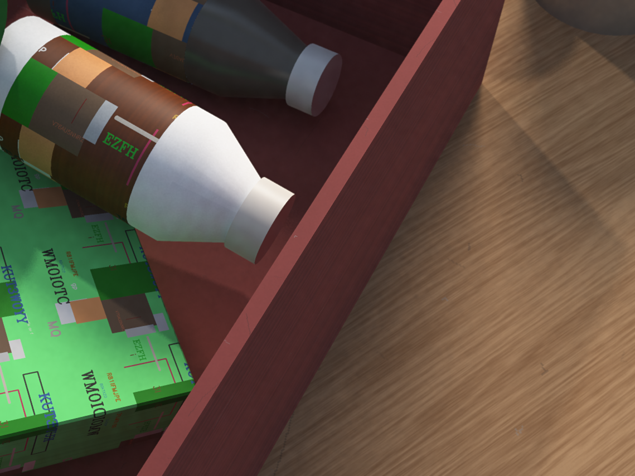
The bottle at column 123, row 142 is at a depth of 31.1 centimeters.
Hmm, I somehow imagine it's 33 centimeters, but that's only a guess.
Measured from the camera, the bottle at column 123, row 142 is 31.1 centimeters away.
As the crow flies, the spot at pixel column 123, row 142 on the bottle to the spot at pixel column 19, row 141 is 4.2 centimeters.
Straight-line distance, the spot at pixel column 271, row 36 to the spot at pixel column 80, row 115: 11.4 centimeters.
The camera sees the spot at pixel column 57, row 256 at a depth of 33.1 centimeters.
